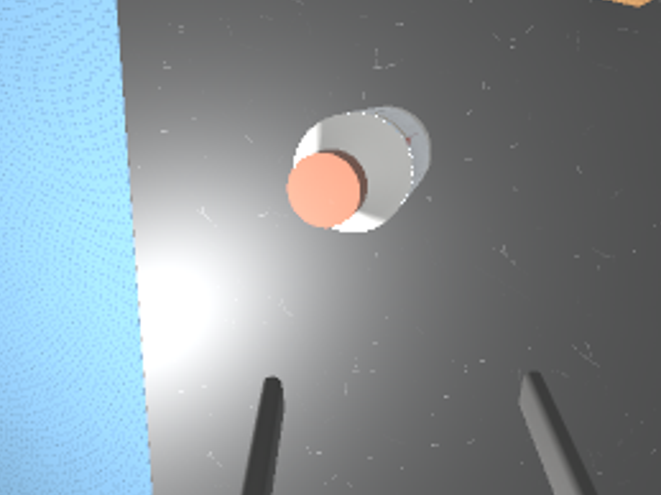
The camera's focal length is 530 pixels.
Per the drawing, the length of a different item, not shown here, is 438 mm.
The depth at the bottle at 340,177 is 203 mm.
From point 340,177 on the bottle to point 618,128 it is 182 mm.
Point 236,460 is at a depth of 438 mm.
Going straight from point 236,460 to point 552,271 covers 293 mm.
